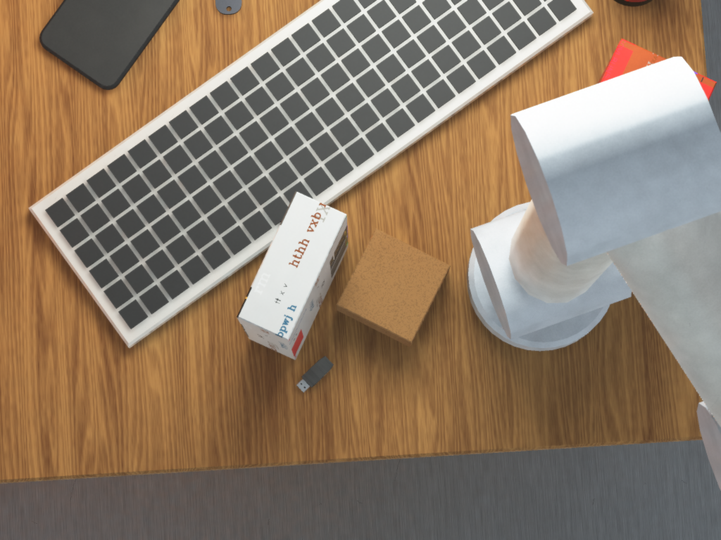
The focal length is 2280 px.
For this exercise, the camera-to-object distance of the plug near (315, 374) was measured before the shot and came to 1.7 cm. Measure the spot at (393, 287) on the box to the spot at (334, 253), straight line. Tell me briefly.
It comes to 0.09m.

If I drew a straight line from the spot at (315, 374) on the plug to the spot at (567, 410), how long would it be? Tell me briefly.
Straight line: 0.19m.

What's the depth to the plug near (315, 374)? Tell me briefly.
About 1.71m, going by the photo. Is 1.7 cm a typo?

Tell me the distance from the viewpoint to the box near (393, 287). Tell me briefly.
I'd say 1.68m.

